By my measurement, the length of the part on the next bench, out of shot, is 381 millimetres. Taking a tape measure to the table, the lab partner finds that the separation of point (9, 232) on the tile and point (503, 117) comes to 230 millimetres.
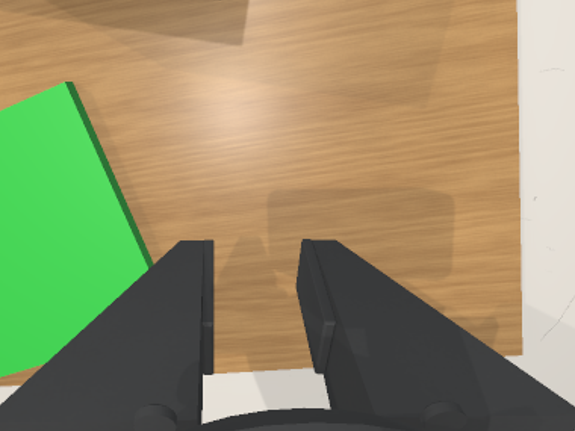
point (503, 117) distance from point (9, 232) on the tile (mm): 230
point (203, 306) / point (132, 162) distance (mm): 117
